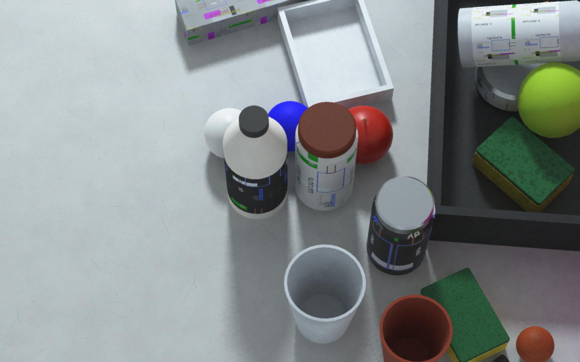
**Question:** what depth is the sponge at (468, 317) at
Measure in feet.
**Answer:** 4.6 ft.

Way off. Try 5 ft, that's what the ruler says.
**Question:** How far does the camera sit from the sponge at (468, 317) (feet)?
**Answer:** 5 ft.

